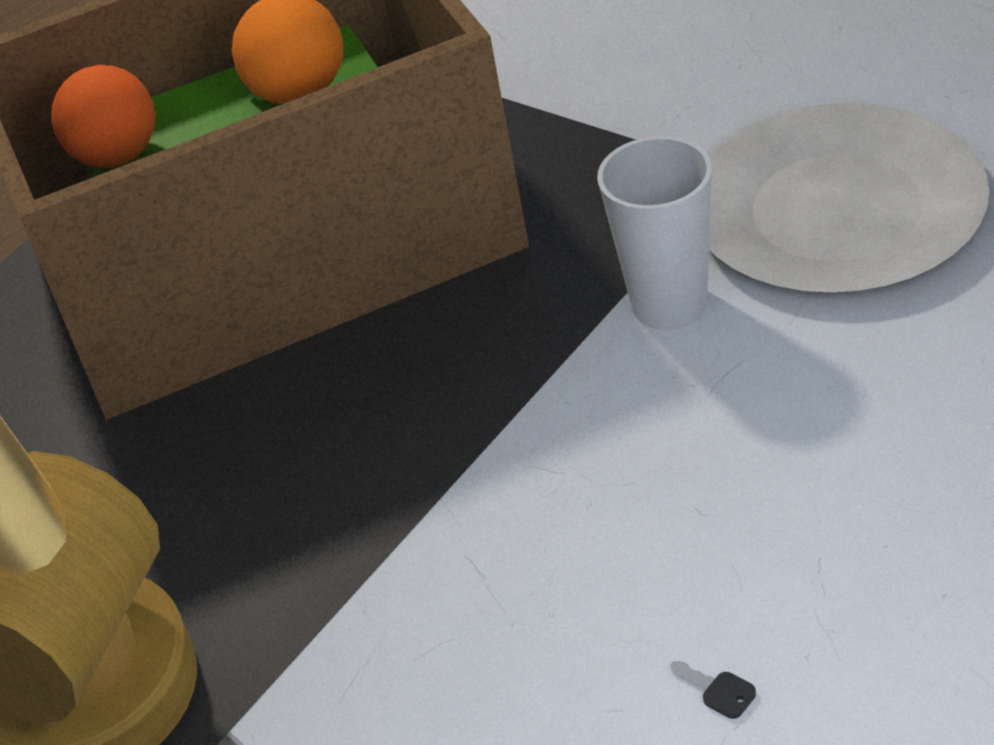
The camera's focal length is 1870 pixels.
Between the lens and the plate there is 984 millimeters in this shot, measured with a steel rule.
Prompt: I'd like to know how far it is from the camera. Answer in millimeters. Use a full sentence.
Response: The z-distance from the camera to the plate is 984 millimeters.

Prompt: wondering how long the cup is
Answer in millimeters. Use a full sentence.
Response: The overall length of the cup works out to 96 millimeters.

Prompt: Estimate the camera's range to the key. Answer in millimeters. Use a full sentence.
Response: Measured from the camera, the key is 780 millimeters away.

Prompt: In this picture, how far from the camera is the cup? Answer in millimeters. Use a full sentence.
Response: The z-distance from the camera to the cup is 888 millimeters.

